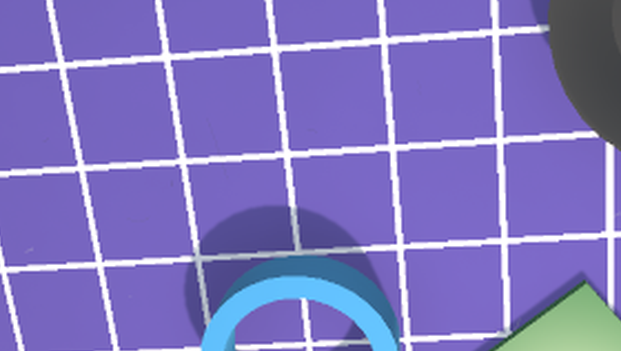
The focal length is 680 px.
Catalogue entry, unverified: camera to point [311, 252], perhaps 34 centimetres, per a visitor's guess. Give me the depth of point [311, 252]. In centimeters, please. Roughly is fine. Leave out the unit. 35
